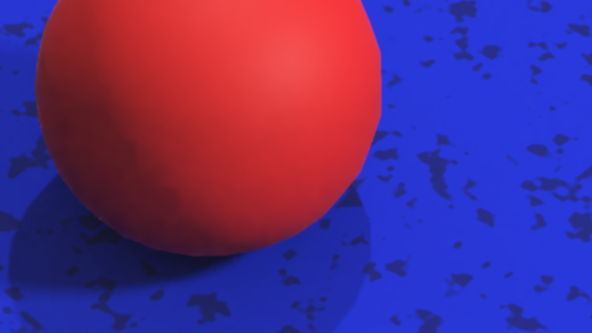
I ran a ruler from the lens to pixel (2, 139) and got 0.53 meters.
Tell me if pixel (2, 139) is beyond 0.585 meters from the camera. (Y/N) N
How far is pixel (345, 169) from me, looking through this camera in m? Approximately 0.494 meters
